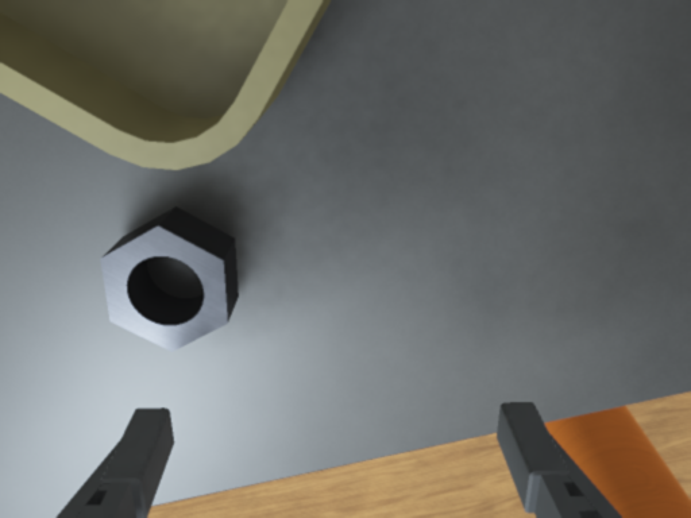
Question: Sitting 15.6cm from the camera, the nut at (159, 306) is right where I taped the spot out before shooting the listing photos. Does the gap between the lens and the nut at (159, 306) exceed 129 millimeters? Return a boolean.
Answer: True

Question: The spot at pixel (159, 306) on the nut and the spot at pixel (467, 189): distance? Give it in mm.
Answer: 85

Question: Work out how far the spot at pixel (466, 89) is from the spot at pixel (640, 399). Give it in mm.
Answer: 105

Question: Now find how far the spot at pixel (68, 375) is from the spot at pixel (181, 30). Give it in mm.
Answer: 104

